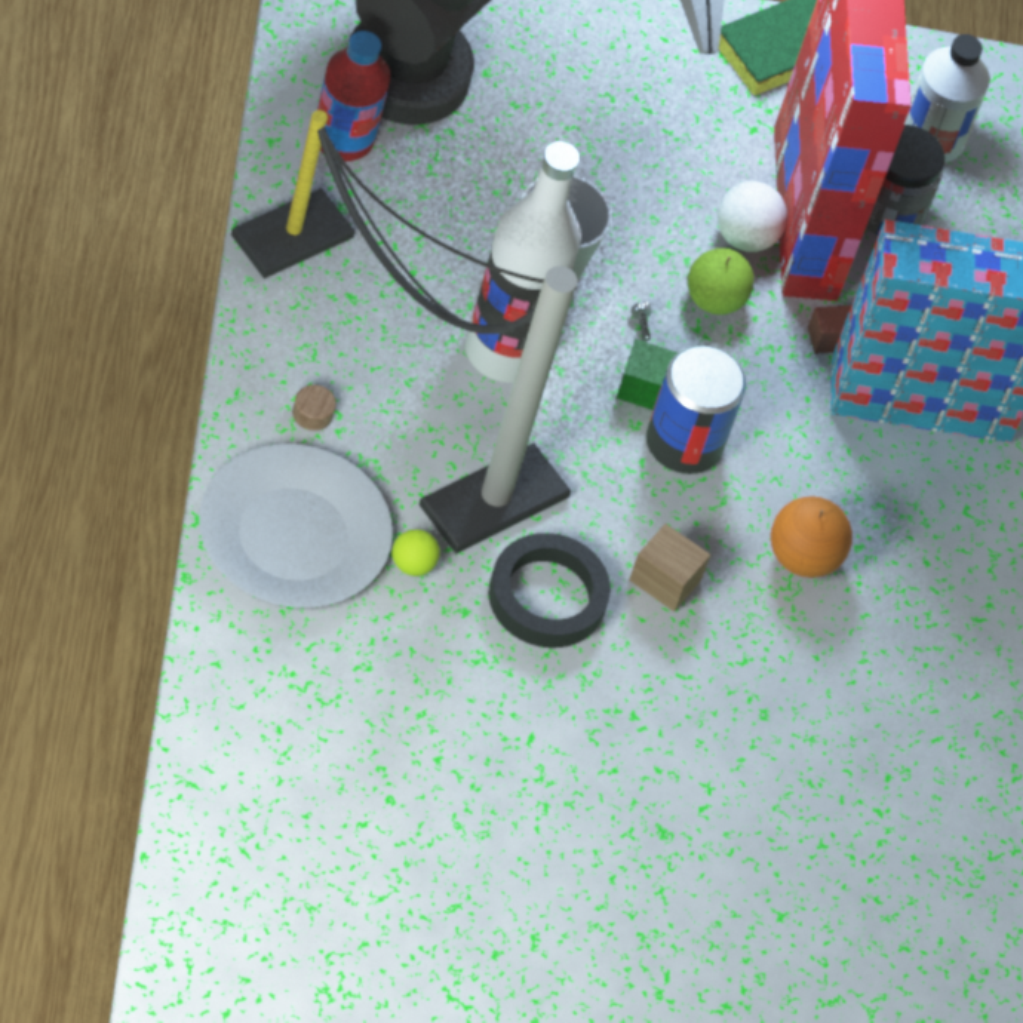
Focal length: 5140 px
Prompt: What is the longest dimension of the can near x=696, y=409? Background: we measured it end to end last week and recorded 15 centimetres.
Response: 15 centimetres

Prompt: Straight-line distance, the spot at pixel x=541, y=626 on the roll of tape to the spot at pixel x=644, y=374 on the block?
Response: Around 35 centimetres

